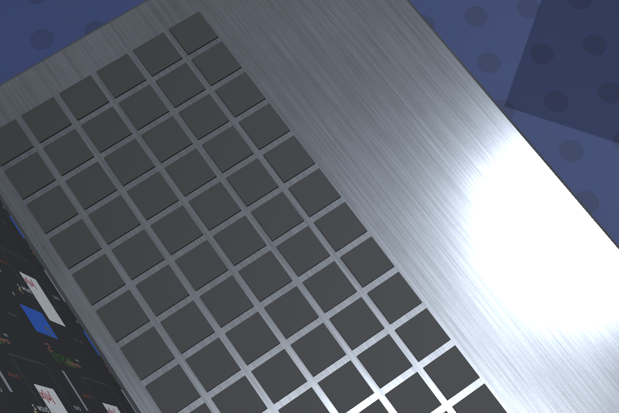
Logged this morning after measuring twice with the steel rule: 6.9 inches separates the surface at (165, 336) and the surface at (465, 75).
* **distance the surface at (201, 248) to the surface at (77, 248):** 2 inches
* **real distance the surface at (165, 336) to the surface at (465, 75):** 6.9 inches
